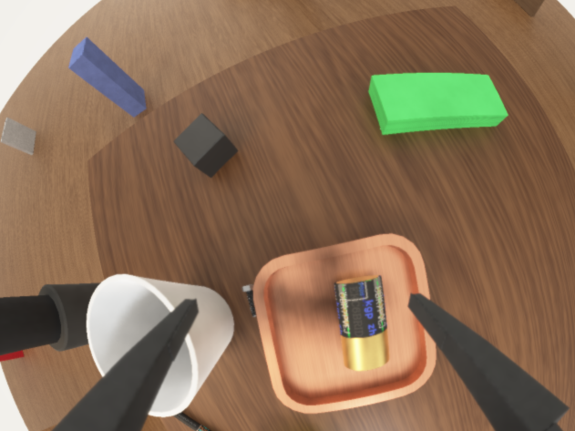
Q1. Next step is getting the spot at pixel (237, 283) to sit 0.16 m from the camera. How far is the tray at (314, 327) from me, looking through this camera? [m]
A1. 0.179 meters

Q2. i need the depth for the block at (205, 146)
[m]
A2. 0.184 meters

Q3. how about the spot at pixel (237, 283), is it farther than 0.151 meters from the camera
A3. Yes

